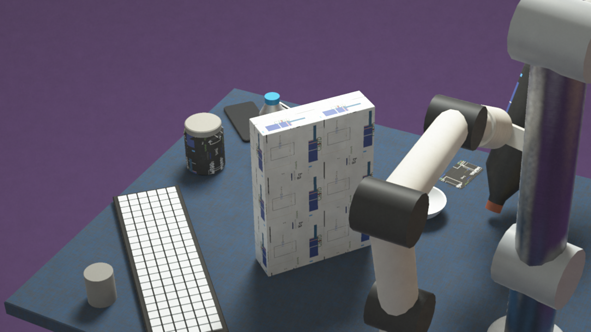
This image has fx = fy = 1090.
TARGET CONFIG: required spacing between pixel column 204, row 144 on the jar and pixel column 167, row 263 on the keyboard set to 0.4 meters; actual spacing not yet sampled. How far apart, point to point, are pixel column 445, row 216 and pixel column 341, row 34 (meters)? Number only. 2.45
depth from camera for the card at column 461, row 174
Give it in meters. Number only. 2.16
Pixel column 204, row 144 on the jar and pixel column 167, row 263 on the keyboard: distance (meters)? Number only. 0.29
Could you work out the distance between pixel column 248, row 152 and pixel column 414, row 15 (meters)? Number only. 2.45
